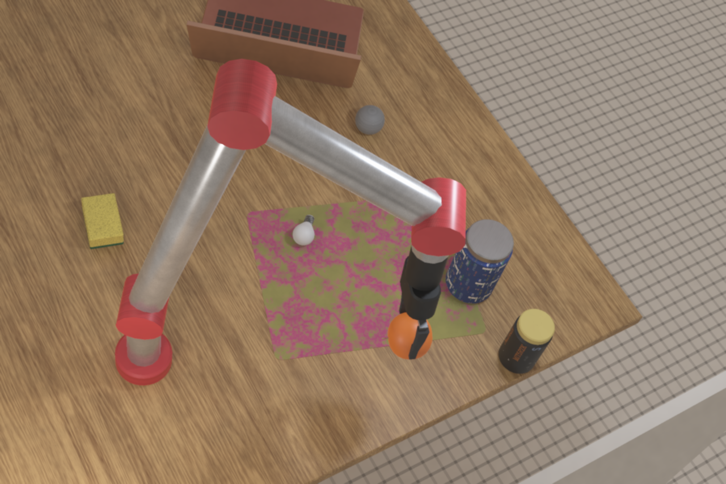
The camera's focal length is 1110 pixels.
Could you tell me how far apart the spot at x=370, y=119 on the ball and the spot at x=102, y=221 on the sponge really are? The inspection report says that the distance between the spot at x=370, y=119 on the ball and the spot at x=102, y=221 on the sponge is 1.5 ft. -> 1.5 ft
